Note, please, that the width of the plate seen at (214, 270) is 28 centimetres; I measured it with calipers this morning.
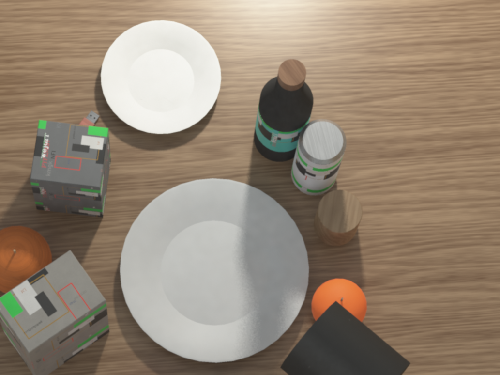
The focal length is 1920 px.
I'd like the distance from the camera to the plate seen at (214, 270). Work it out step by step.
Physical span ≈ 28.0 cm, as given
Endpoints: (122, 247), (305, 293)
Span in the image = √((305 − 122)² + (293 − 247)²) = 189 px
Depth = focal length × physical span / span in the image = 1920 × 28.0 / 189 = 284.4 cm
